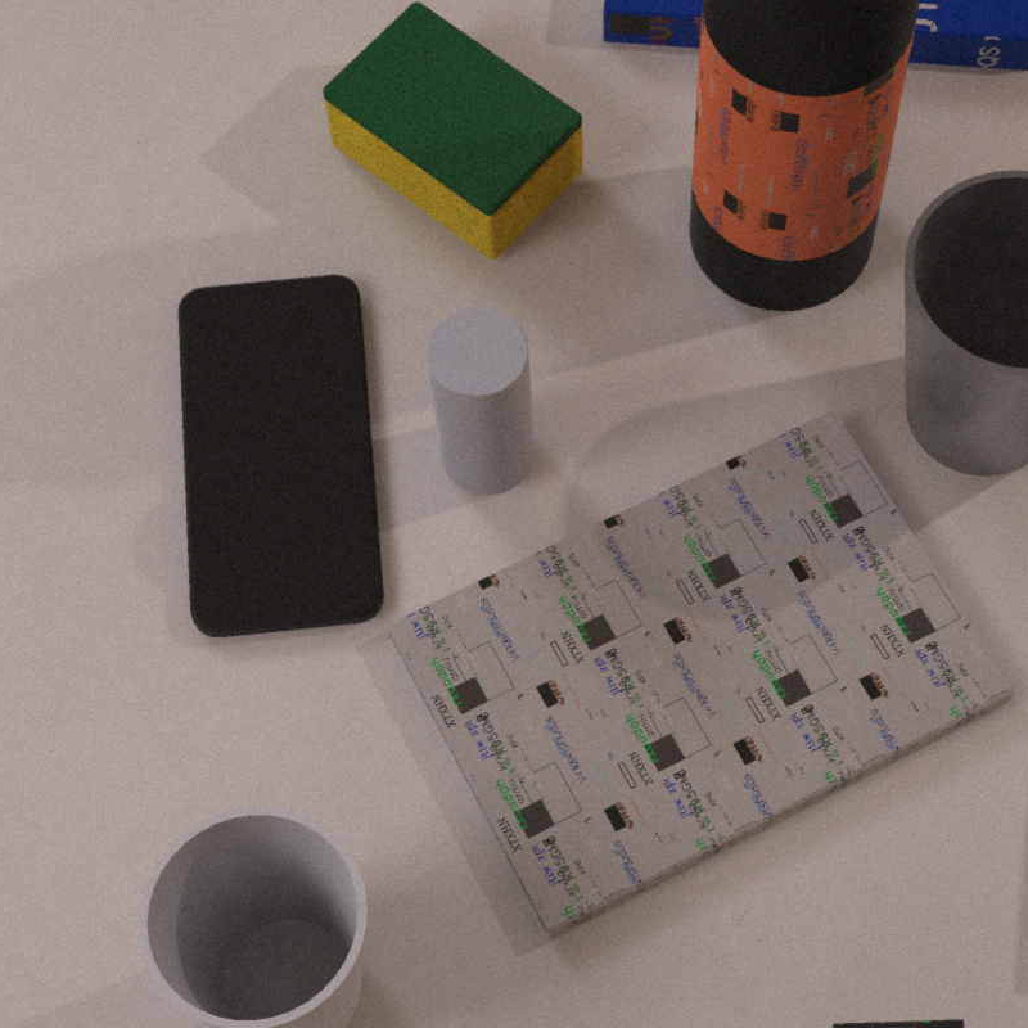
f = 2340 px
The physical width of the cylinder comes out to 3.6cm.
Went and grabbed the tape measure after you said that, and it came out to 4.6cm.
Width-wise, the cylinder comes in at 4.6cm.
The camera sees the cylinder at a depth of 108.5cm.
